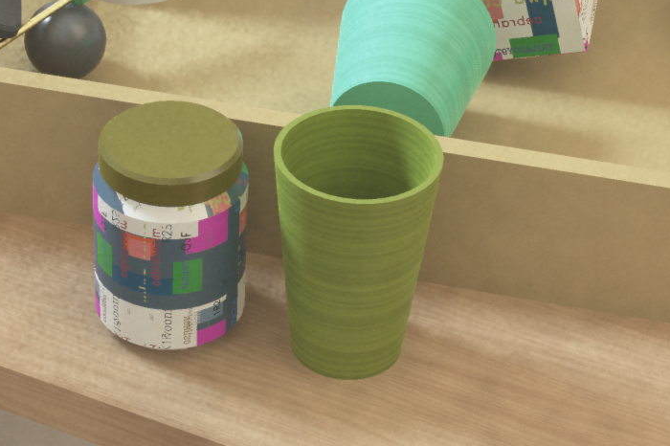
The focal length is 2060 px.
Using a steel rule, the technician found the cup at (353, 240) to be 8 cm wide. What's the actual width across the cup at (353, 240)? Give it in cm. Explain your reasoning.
Physical size = 8.0 cm (given)
So the width is 8.0 cm.
